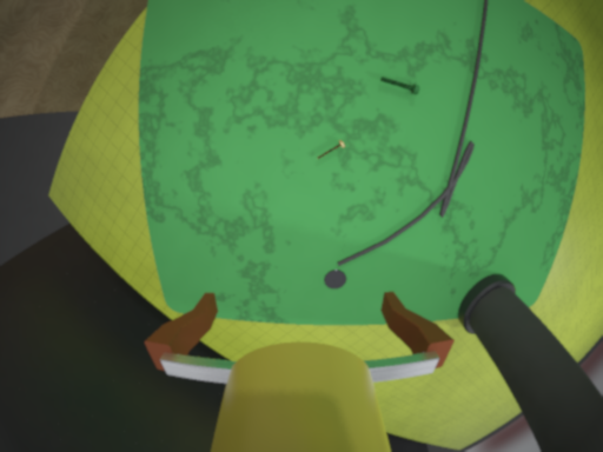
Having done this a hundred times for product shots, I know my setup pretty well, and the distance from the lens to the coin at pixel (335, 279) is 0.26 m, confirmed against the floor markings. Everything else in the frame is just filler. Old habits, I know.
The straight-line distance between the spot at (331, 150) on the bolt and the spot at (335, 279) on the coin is 0.129 m.
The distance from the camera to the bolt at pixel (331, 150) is 0.211 m.
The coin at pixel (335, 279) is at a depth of 0.26 m.
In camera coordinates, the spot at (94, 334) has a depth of 0.273 m.
